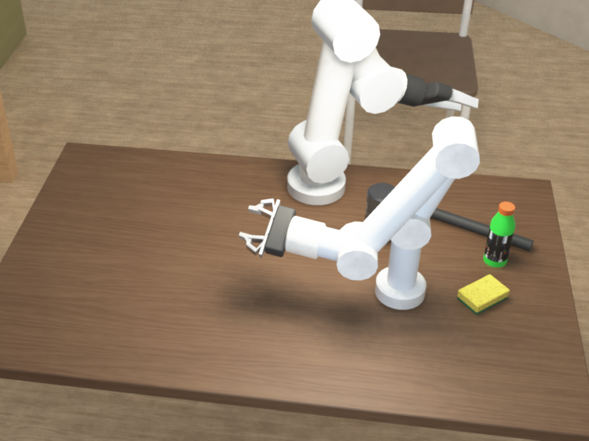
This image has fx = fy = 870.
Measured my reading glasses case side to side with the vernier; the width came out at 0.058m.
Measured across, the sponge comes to 0.06m.
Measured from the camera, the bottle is 1.75m away.
